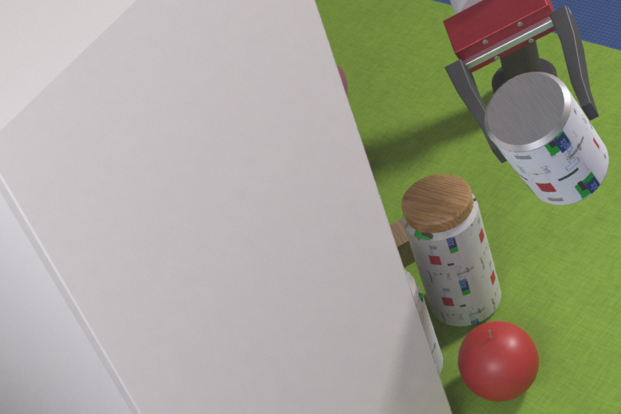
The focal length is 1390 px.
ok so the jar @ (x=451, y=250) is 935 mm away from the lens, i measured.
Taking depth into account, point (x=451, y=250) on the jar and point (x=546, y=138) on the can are 163 mm apart.
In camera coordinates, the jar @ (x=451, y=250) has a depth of 935 mm.
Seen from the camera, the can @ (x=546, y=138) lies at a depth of 792 mm.
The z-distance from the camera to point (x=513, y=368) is 907 mm.
